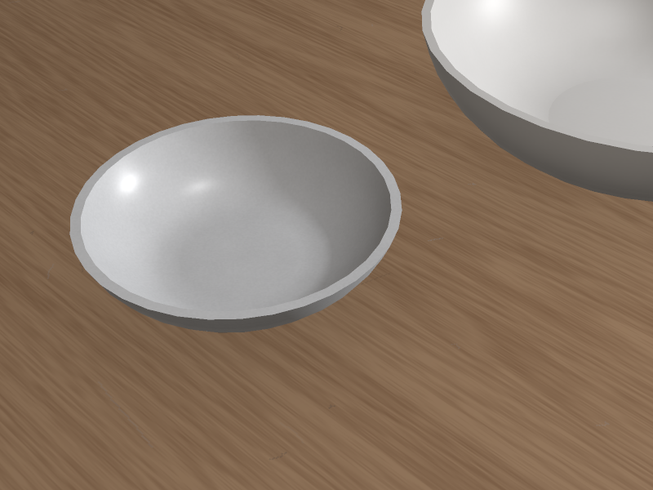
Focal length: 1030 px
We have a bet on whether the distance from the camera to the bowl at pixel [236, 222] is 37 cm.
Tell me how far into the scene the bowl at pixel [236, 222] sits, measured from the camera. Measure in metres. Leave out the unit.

0.319

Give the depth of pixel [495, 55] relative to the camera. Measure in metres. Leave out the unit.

0.374

